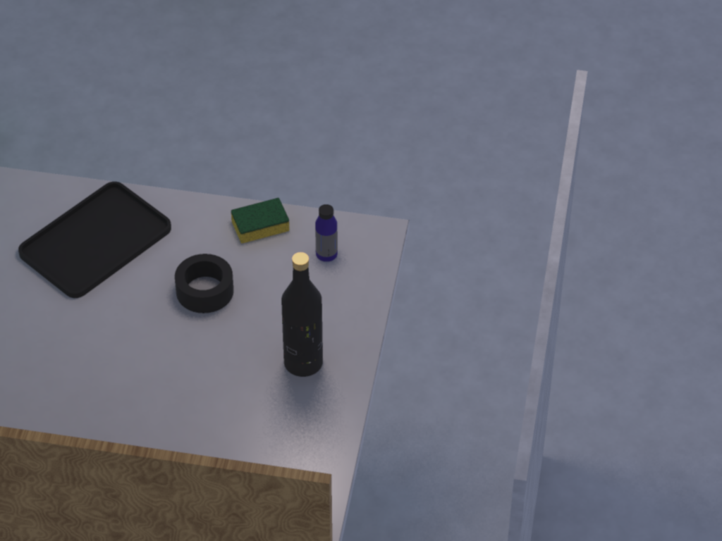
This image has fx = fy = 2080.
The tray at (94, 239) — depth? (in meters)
Its depth is about 4.23 m.
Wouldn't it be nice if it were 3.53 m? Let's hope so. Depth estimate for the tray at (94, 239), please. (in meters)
I'd estimate 4.23 m.
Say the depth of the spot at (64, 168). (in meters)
5.42 m or so.
